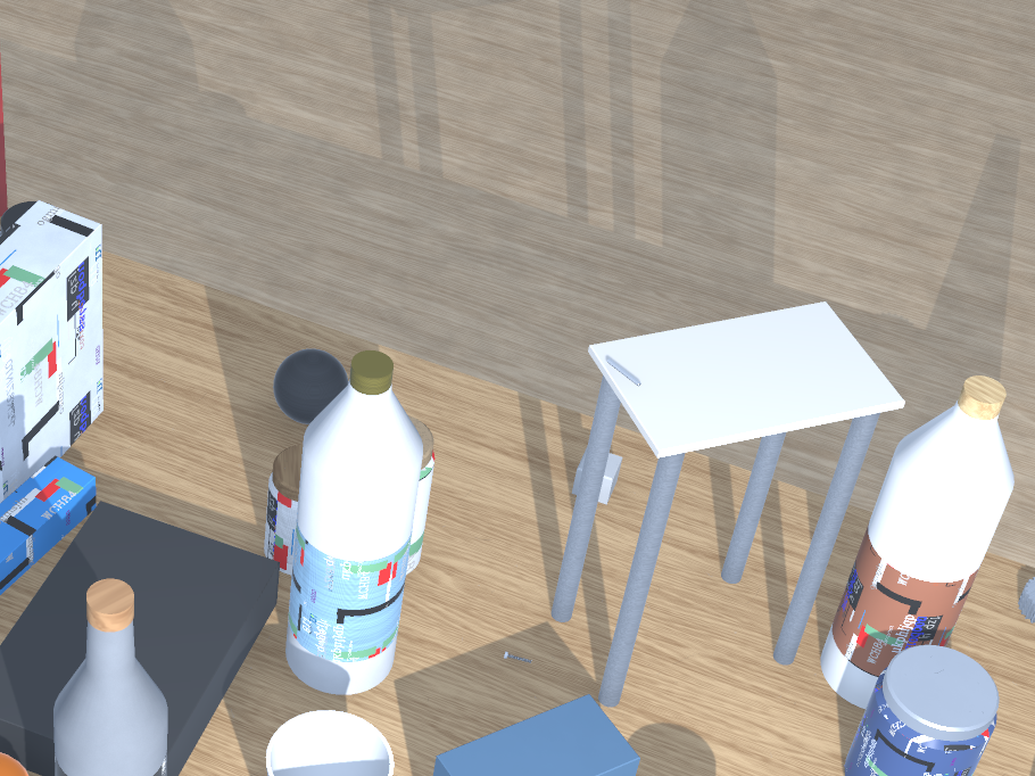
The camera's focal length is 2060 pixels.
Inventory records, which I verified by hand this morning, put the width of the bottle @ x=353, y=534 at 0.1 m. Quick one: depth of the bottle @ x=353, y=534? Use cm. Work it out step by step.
True span ≈ 10.0 cm (your figure)
Endpoints: (297, 517), (412, 527)
Span in the image = sqrt((412 - 297)^2 + (527 - 517)^2) = 115 px
Distance from the camera = focal length * true span / span in the image = 2060 * 10.0 / 115 = 179.1 cm
